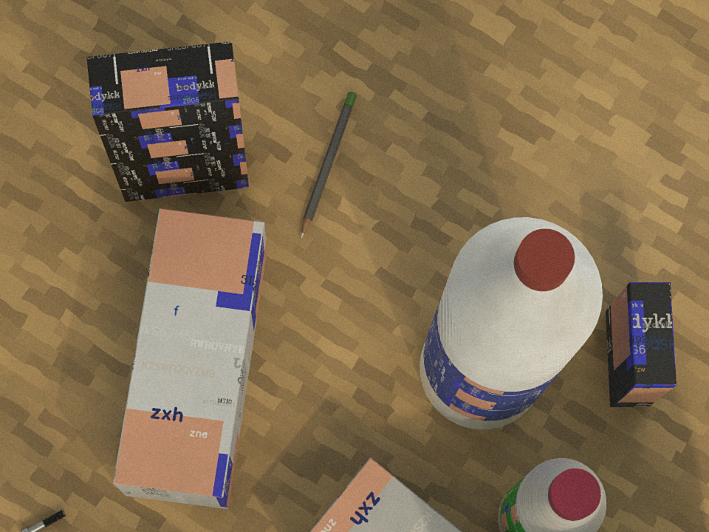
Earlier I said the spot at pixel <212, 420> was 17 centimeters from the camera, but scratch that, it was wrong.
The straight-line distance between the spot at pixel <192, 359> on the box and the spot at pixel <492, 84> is 31.7 centimeters.
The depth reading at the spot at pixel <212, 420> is 102.4 centimeters.
